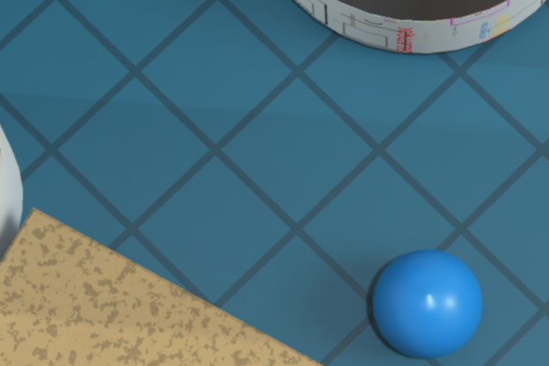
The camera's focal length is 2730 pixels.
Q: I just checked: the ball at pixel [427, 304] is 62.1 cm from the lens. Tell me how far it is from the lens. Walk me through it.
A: Depth ≈ 62.1 cm, as given
No estimate is needed, so the answer is 62.1 cm.
